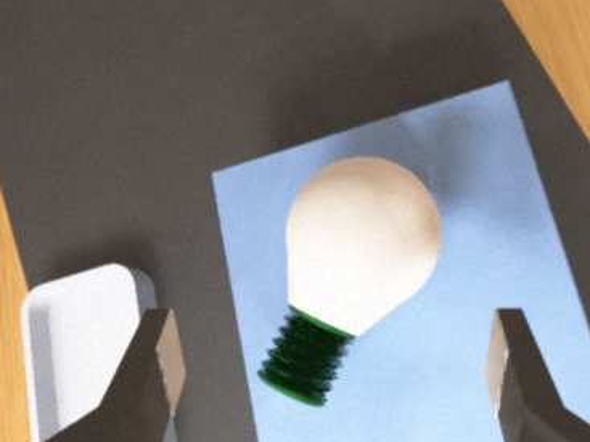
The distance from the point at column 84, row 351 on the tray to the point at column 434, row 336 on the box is 7.3 in.
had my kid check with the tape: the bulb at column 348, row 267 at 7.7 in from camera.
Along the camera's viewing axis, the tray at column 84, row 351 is 12.9 in out.
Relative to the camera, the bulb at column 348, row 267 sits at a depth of 7.7 in.
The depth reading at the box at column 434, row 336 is 9 in.
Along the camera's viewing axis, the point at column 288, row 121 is 12.8 in out.
